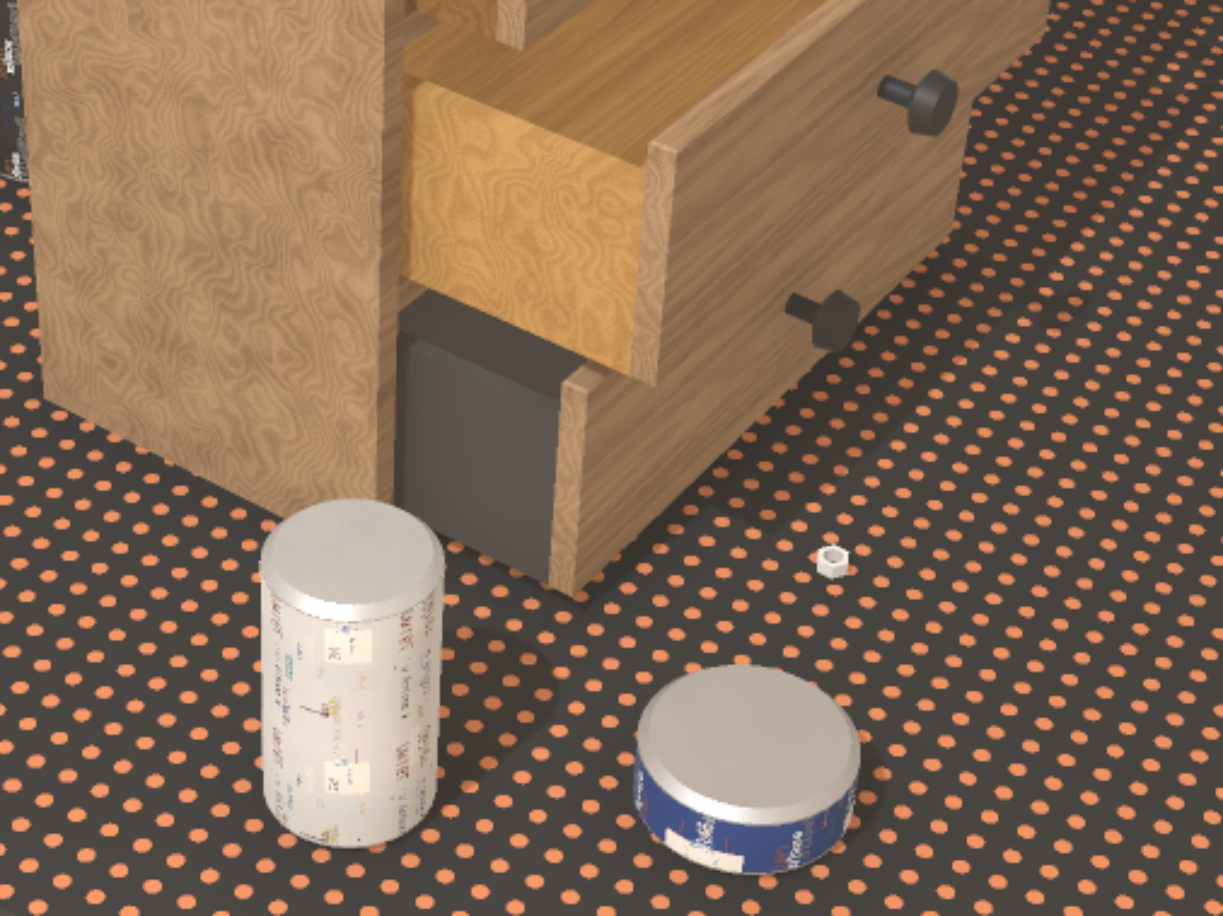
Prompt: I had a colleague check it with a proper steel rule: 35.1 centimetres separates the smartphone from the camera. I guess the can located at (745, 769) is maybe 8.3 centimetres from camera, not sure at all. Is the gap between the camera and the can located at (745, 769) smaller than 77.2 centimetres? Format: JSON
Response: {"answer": false}

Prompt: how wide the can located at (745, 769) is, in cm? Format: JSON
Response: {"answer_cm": 8.2}

